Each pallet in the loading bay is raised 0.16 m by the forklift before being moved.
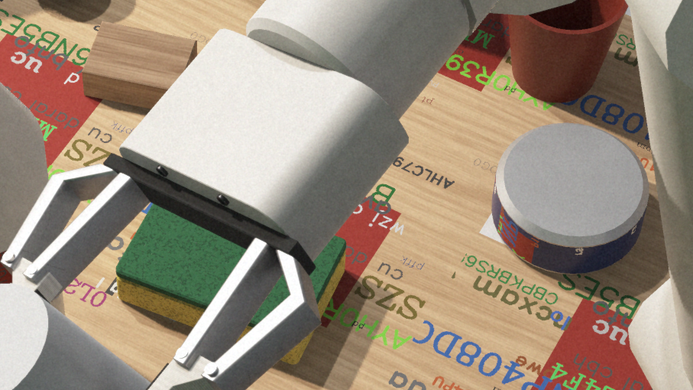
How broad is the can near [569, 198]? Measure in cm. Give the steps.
Depth ≈ 120.8 cm
Edge pixels: (494, 182), (644, 214)
Size in pixels = √((644 − 494)² + (214 − 182)²) = 153 px
Focal length ≈ 2200 px
Real size = depth × size in pixels / focal length = 120.8 × 153 / 2200 = 8.4 cm
